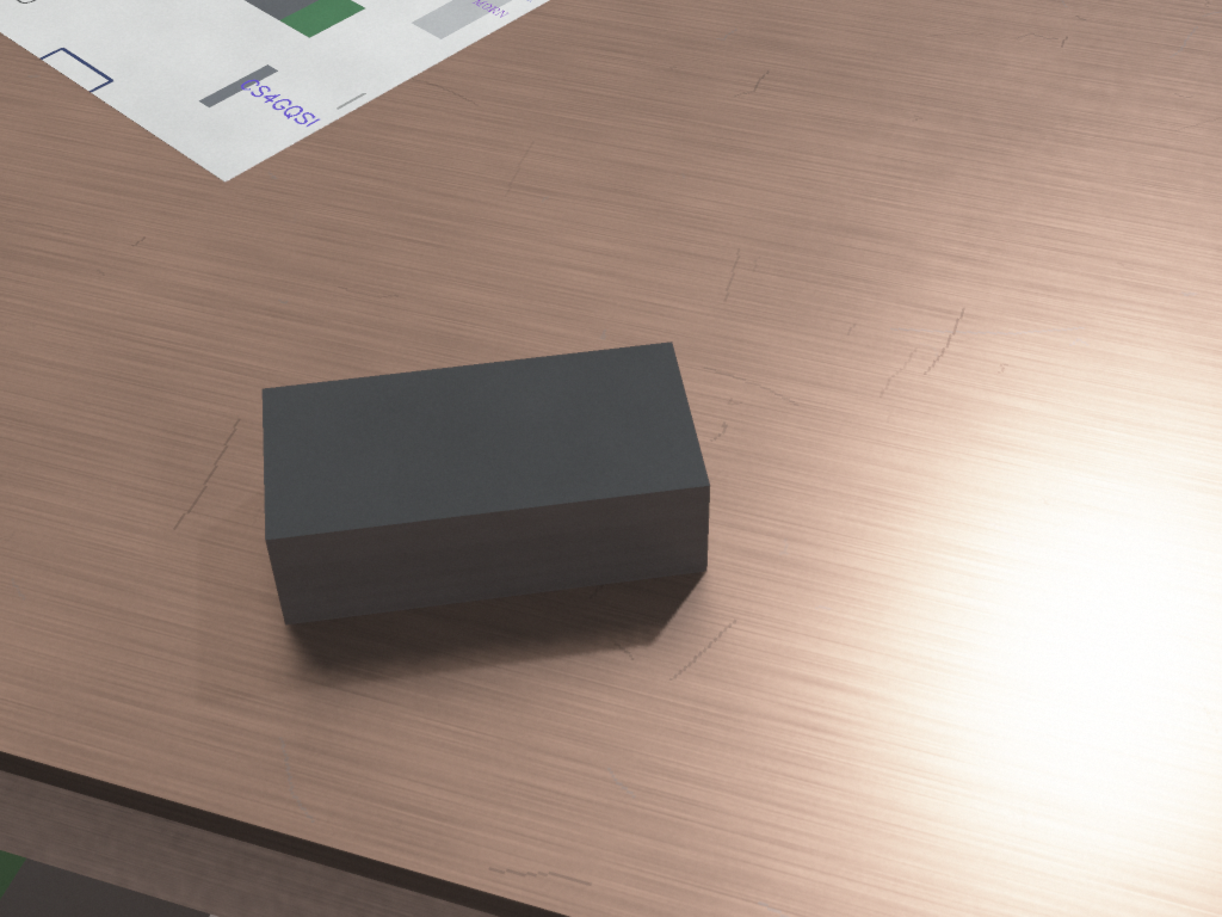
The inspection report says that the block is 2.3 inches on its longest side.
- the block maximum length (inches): 2.3
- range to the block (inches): 9.2
